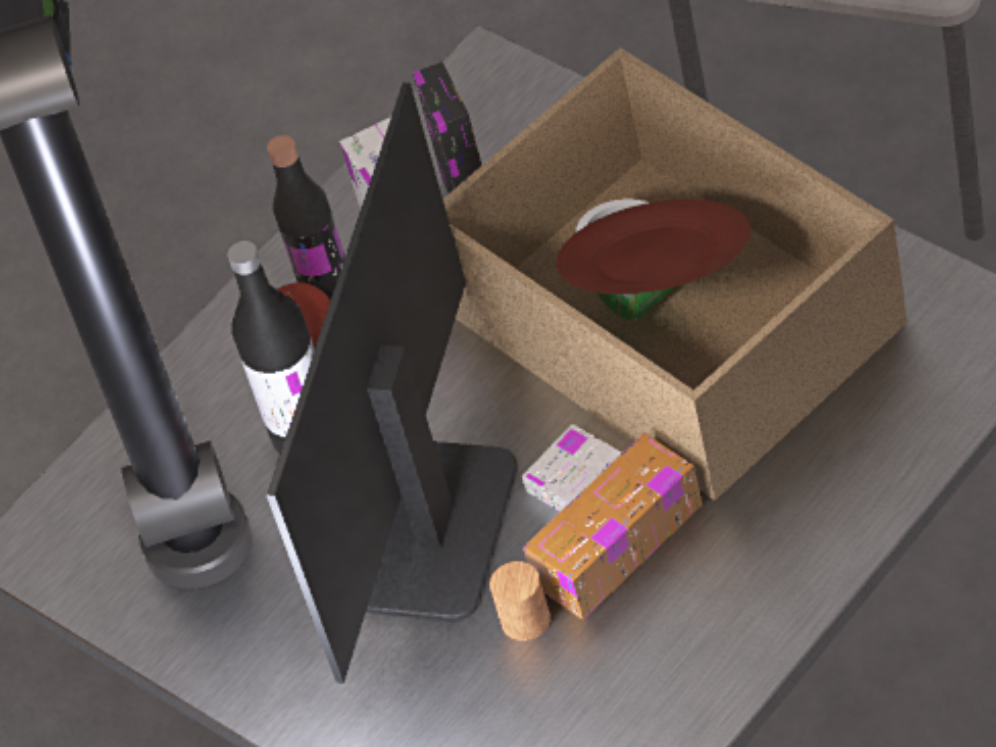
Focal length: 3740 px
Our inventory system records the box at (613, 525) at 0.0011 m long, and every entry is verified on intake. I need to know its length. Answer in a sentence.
Roughly 0.2 m. The 0.0011 m figure must have the wrong number or unit.
